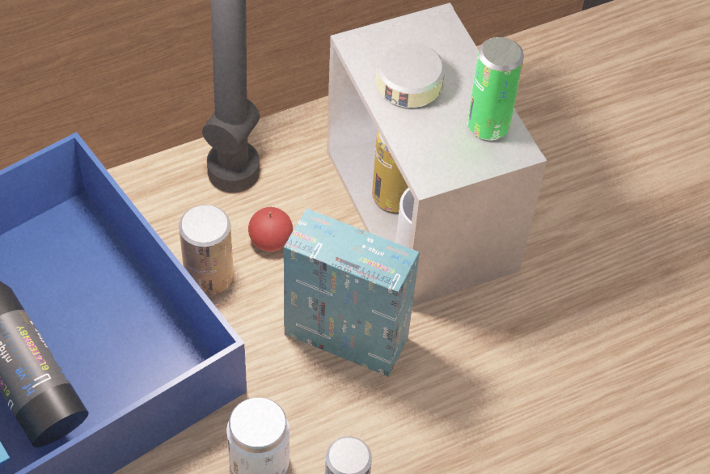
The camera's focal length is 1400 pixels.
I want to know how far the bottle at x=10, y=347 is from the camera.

About 1.67 m.

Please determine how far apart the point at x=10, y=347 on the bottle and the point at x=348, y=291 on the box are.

Approximately 0.41 m.

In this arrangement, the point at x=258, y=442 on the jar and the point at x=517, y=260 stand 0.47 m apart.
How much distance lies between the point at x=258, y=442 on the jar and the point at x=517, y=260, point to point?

0.47 m, going by the figure you gave.

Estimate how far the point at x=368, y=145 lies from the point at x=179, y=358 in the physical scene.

I get 0.44 m.

